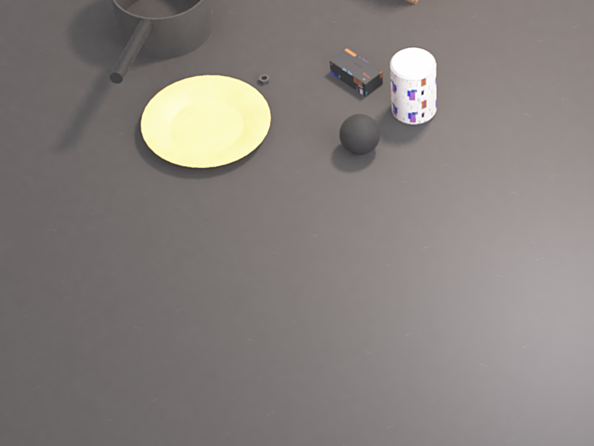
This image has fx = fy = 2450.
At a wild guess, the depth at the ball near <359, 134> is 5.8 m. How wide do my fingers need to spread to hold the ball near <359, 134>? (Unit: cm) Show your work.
Distance ≈ 395.6 cm
Opposite edges: (339, 134), (379, 134)
Size in the image = 379 - 339 = 40 px
Real size = distance · size in the image / focal length = 395.6 · 40 / 2450 = 6.5 cm
